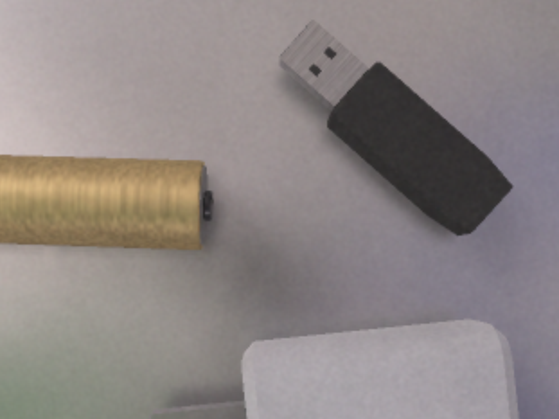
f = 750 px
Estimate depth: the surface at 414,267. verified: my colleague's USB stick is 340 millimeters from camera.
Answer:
About 128 millimeters.
